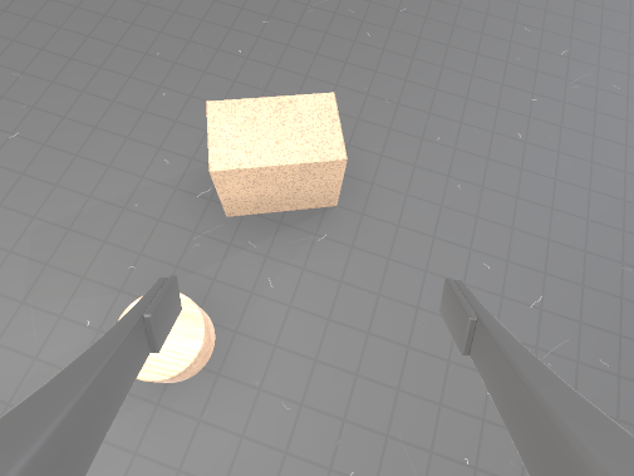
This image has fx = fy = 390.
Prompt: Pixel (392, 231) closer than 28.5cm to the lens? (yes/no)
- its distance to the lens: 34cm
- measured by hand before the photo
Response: no

